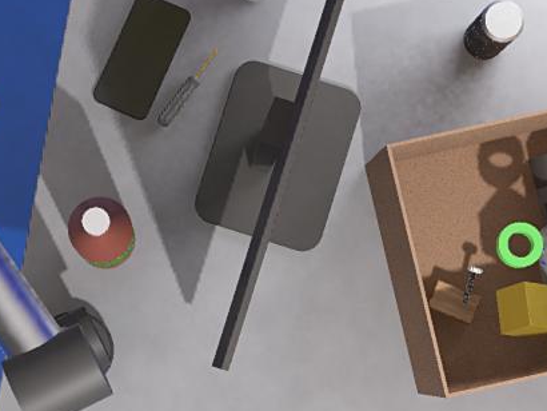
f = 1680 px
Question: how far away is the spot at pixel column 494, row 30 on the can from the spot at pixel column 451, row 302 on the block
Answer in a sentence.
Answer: A straight line from the spot at pixel column 451, row 302 on the block to the spot at pixel column 494, row 30 on the can would be 35 centimetres long.

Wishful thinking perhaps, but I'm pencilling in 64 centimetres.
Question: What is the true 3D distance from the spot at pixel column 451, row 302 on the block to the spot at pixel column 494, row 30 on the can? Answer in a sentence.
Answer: The distance from the spot at pixel column 451, row 302 on the block to the spot at pixel column 494, row 30 on the can is 35 centimetres.

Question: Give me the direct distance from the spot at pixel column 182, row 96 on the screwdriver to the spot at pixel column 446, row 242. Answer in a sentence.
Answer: Taking depth into account, the spot at pixel column 182, row 96 on the screwdriver and the spot at pixel column 446, row 242 are 39 centimetres apart.

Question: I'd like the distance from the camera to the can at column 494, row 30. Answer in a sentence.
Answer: The can at column 494, row 30 has a depth from the camera of 208 centimetres.

